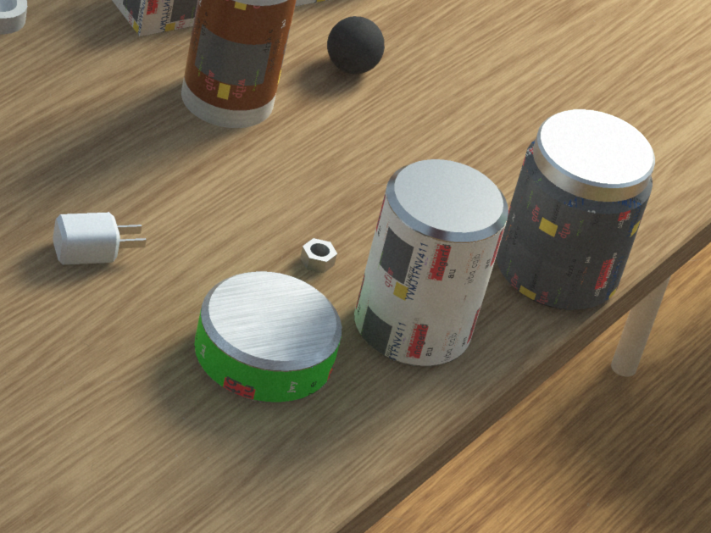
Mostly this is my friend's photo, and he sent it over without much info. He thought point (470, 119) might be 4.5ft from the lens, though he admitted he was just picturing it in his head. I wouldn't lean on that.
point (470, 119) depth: 5.7ft.
